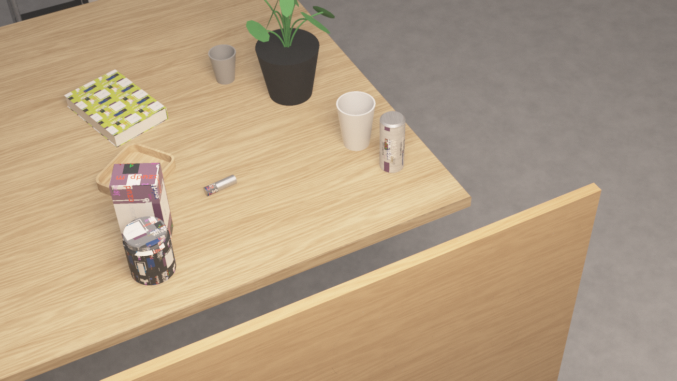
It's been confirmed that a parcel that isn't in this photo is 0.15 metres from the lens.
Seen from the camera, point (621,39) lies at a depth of 3.55 metres.
